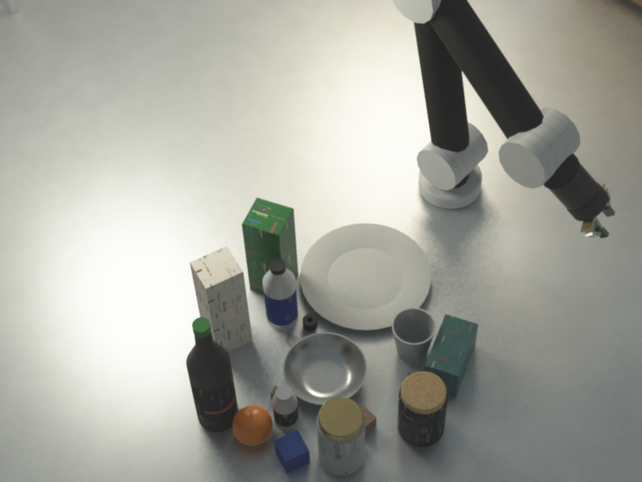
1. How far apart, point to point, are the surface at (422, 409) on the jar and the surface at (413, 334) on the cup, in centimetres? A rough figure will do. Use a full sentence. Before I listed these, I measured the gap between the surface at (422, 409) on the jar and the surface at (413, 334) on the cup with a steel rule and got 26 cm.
As the crow flies, the surface at (422, 409) on the jar to the surface at (413, 334) on the cup is 26 cm.
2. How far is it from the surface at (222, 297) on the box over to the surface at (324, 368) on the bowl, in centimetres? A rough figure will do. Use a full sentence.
Measured in 3D, the distance from the surface at (222, 297) on the box to the surface at (324, 368) on the bowl is 26 cm.
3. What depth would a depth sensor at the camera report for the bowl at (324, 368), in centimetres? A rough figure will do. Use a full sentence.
Along the camera's viewing axis, the bowl at (324, 368) is 230 cm out.
